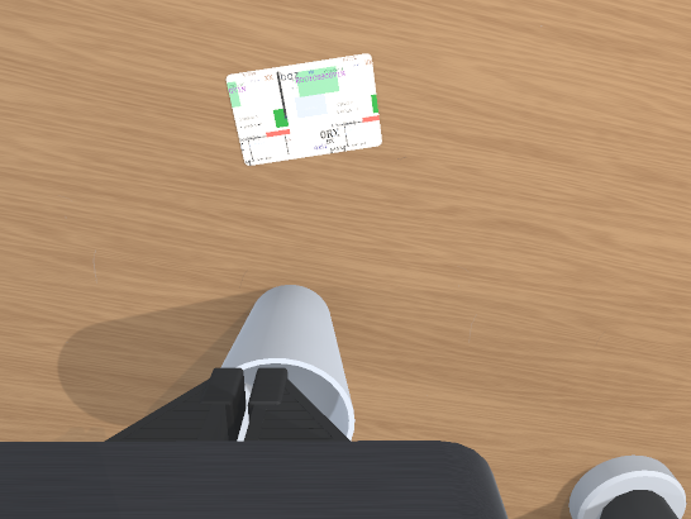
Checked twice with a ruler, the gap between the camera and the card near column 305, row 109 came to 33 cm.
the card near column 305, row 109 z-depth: 33 cm
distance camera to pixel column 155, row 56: 32 cm
